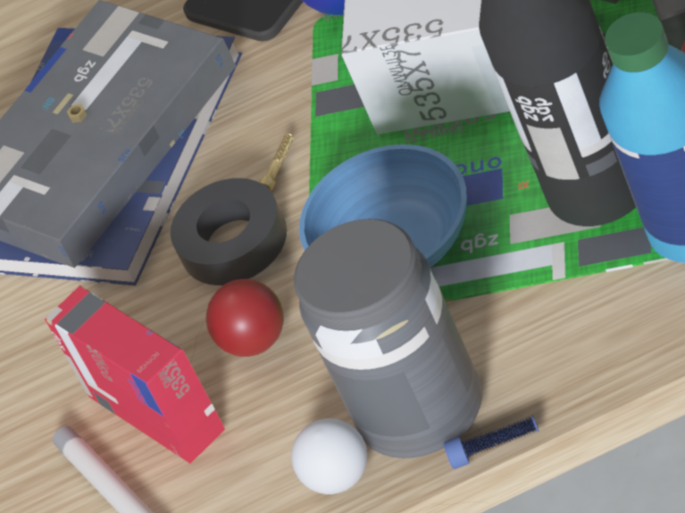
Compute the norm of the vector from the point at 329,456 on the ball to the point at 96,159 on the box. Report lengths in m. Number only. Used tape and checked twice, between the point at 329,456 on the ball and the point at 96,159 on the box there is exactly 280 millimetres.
0.28
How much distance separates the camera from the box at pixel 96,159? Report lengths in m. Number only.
2.08
